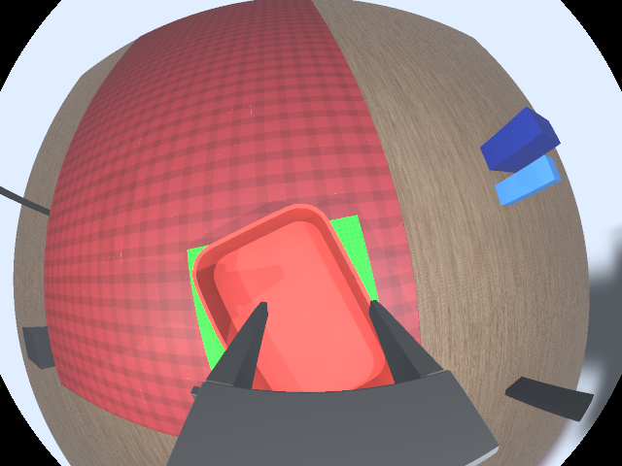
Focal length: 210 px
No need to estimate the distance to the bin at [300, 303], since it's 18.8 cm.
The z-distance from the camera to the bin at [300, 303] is 18.8 cm.
